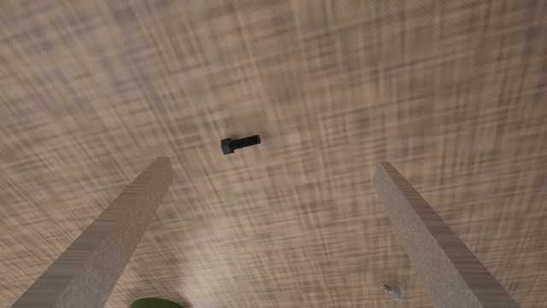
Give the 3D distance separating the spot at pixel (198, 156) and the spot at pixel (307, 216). 121 mm
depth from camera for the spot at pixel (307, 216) 257 mm
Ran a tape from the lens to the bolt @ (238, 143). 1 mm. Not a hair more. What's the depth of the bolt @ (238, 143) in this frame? About 206 mm, going by the photo. Is 1 mm a typo?
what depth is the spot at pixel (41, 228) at 284 mm
